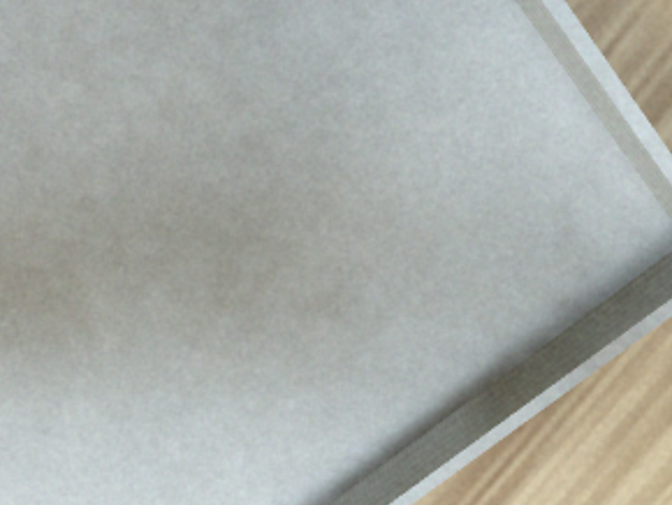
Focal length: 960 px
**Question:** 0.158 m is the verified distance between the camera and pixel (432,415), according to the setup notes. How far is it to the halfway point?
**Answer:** 0.079 m.

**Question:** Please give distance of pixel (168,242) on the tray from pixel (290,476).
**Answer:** 0.045 m.

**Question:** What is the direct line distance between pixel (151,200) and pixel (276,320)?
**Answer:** 0.027 m.

